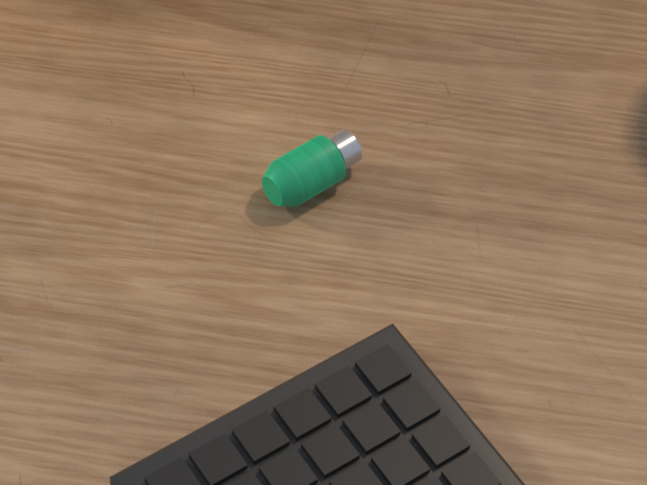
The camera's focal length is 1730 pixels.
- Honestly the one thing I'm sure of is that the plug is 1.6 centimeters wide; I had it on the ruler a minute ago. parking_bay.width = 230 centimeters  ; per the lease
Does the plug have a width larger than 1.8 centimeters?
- No.
